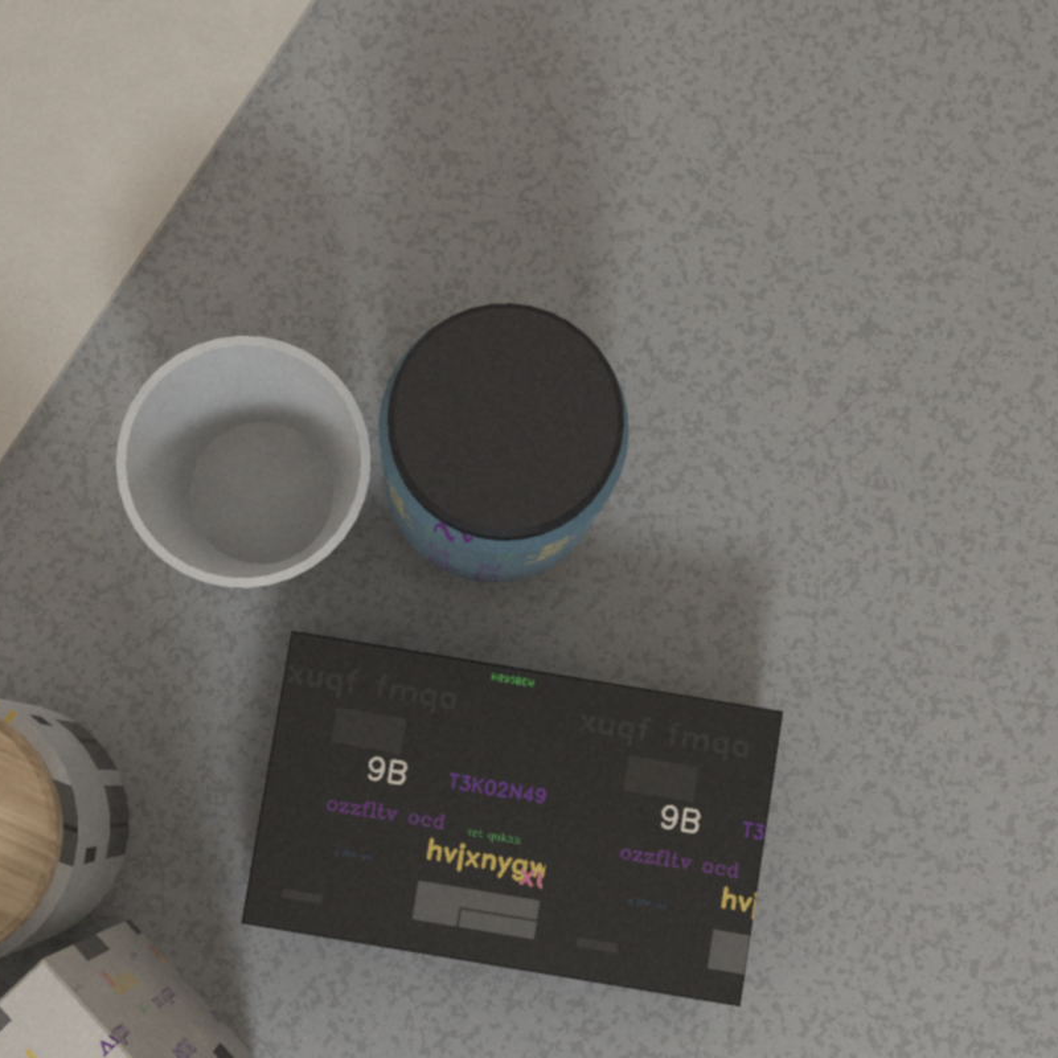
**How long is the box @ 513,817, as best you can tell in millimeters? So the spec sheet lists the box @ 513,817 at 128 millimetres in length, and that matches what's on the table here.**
The stated value is 128 millimetres.

